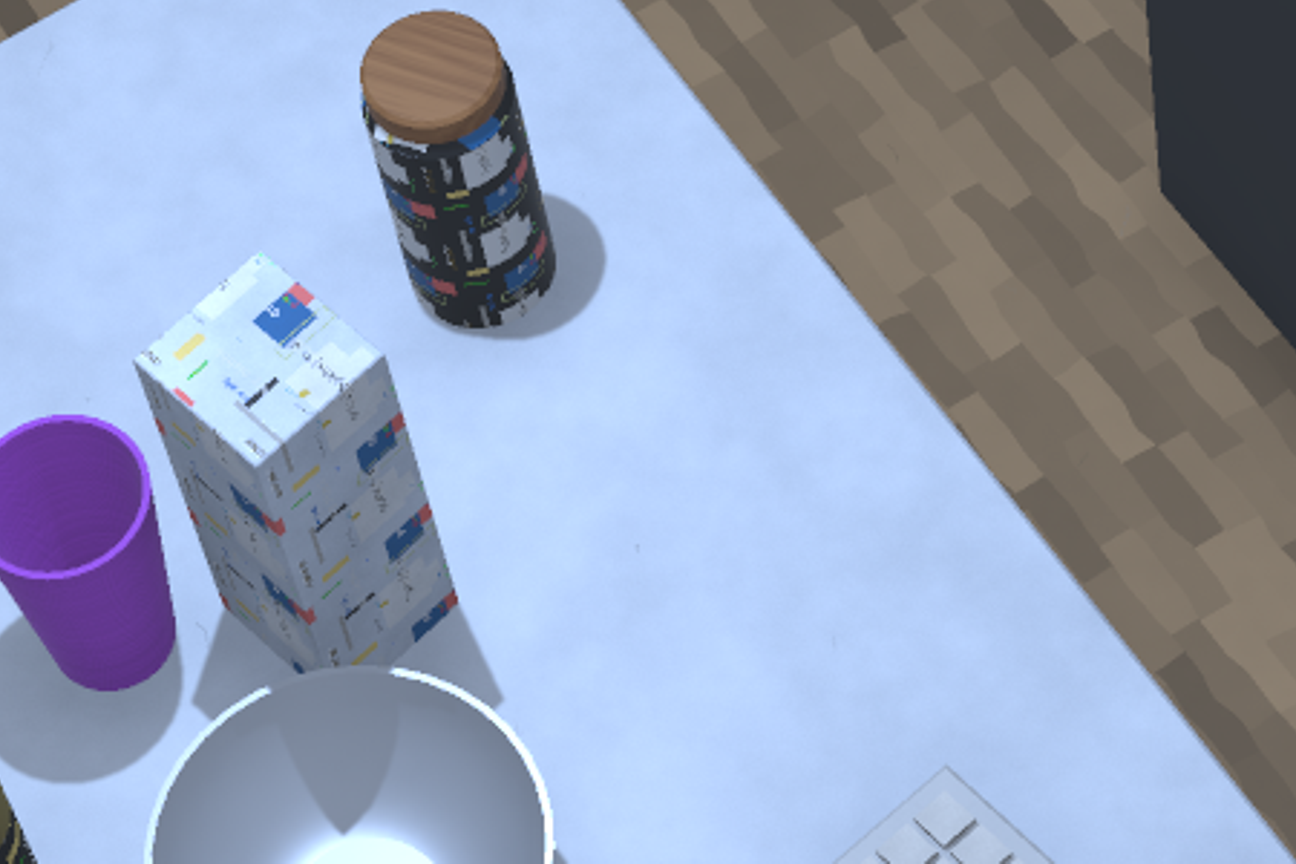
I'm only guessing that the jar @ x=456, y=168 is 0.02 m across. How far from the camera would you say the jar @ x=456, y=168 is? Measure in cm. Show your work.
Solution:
True size ≈ 5.8 cm
Endpoints: (384, 187), (529, 151)
Apparent size = √((529 − 384)² + (187 − 151)²) = 149 px
Focal length ≈ 5310 px
Depth = focal length × true size ÷ apparent size = 5310 × 5.8 ÷ 149 = 206.7 cm
